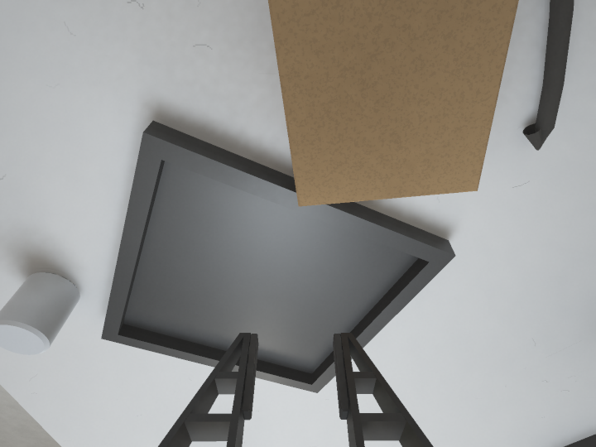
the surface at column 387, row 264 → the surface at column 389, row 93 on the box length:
3.5in.
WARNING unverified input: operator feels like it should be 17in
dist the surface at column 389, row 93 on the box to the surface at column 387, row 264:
3.5in.
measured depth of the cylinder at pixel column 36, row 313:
6.5in.
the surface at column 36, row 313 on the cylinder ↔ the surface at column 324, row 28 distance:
6.8in.
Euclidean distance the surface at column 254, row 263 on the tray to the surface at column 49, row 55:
4.3in.
